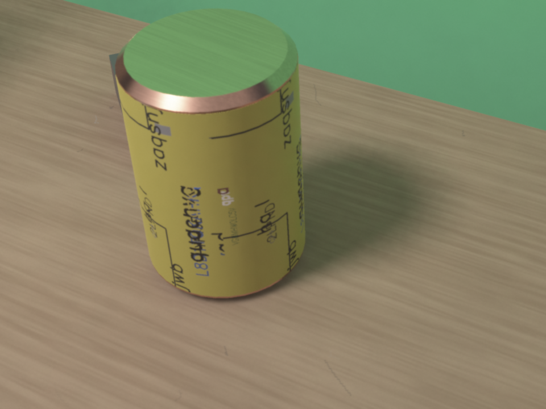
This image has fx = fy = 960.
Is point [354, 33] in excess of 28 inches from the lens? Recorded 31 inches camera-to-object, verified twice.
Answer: yes
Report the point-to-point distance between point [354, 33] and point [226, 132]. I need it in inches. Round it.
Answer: ~15 inches
